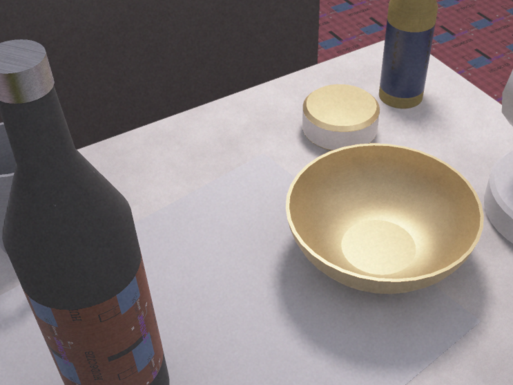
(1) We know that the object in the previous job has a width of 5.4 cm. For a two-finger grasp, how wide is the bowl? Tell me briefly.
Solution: Close to 17.4 cm.
